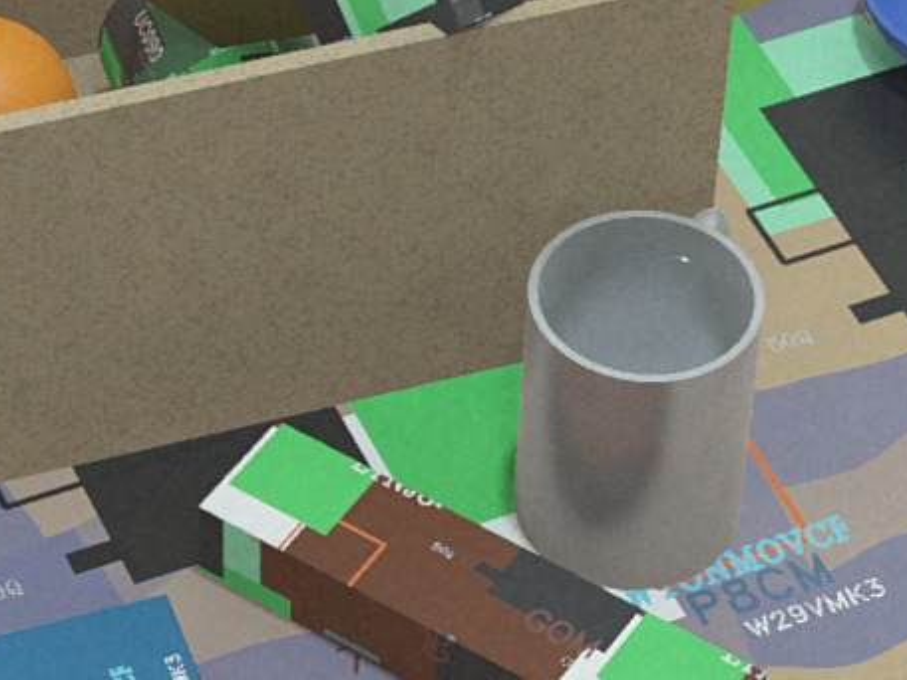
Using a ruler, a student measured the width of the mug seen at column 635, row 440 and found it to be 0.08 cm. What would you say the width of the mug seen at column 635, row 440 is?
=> About 0.08 m, going by the photo. Is 0.08 cm a typo?
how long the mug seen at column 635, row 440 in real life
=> 0.13 m
